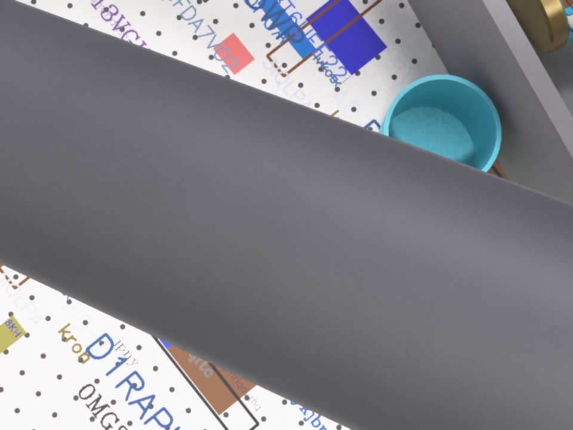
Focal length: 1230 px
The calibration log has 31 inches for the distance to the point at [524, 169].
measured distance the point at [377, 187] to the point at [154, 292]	2 inches
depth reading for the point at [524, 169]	31 inches
